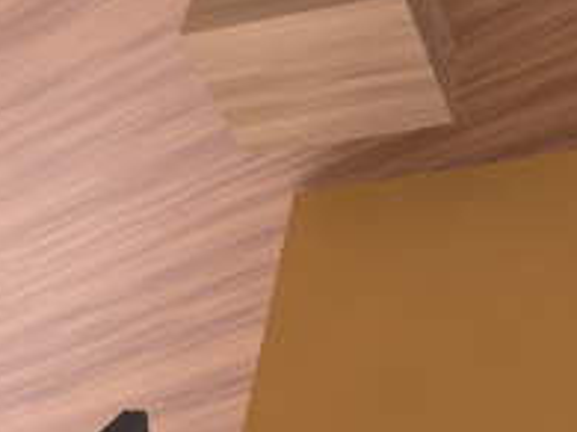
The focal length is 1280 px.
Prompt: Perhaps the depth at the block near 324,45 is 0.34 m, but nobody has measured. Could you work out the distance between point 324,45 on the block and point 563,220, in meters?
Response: 0.058

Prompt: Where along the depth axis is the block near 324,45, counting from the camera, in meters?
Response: 0.215

